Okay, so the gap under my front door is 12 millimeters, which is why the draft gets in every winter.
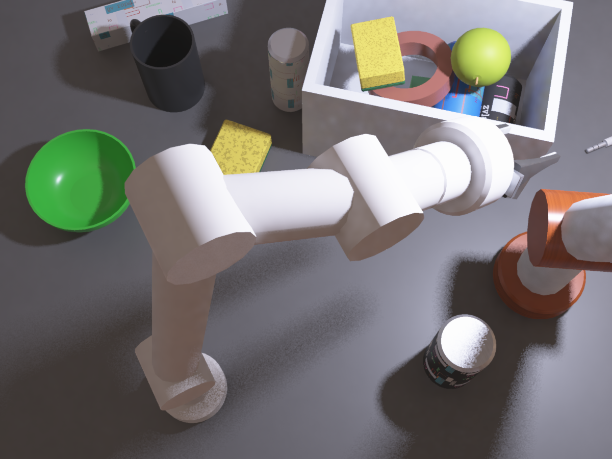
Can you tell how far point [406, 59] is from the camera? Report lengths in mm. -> Approximately 1133 millimeters.
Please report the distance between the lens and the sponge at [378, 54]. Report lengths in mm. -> Approximately 969 millimeters.
